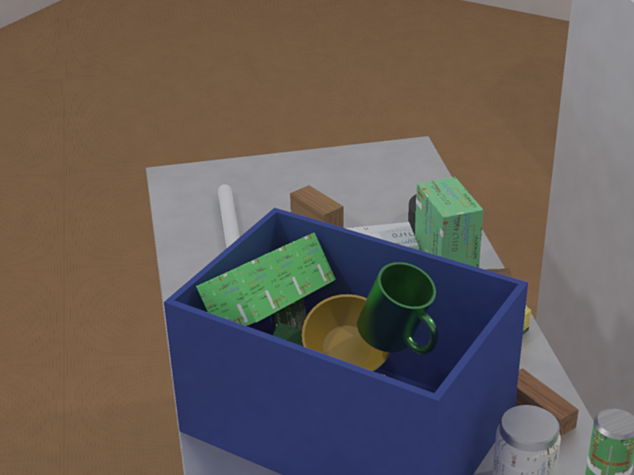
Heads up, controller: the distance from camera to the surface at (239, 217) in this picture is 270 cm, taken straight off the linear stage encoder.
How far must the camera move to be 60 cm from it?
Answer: 210 cm.
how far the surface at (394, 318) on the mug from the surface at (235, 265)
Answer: 35 cm.
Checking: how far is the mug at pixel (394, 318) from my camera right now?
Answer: 186 cm.
